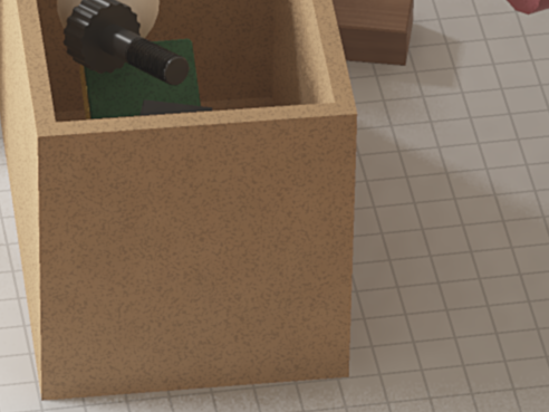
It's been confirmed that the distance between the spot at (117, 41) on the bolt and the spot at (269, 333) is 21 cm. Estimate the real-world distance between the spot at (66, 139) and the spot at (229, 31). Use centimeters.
The vector from the spot at (66, 139) to the spot at (229, 31) has a length of 35 cm.

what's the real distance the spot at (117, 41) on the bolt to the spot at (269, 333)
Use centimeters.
Straight-line distance, the spot at (117, 41) on the bolt to the spot at (269, 333): 21 cm.

